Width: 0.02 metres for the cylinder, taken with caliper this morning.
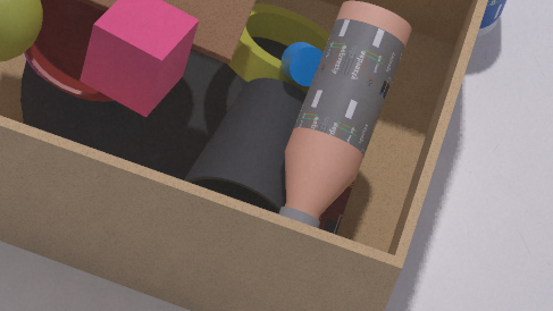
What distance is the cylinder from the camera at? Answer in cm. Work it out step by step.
Physical span = 2.0 cm (as stated)
Edges: (283, 55), (316, 68)
Apparent span = √((316 − 283)² + (68 − 55)²) = 35 px
Focal length ≈ 1890 px
Depth = focal length × physical span ÷ apparent span = 1890 × 2.0 ÷ 35 = 108.0 cm
